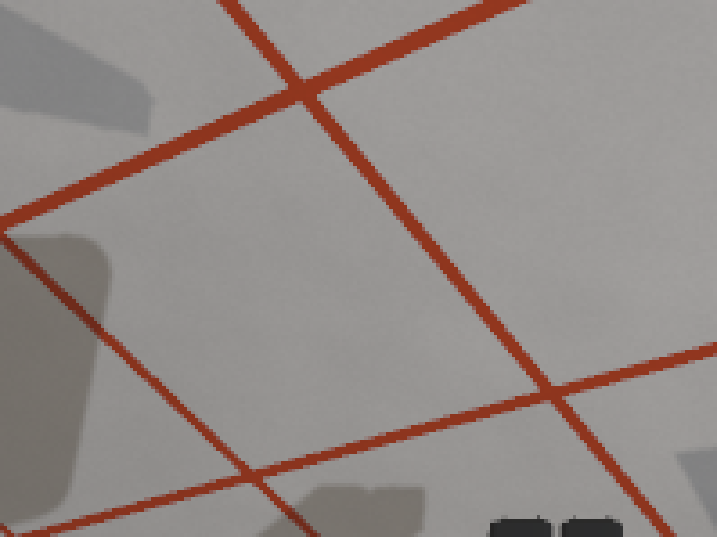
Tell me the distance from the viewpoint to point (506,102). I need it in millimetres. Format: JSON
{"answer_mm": 137}
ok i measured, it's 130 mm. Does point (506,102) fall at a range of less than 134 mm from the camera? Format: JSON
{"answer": true}
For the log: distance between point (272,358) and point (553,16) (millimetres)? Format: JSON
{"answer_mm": 66}
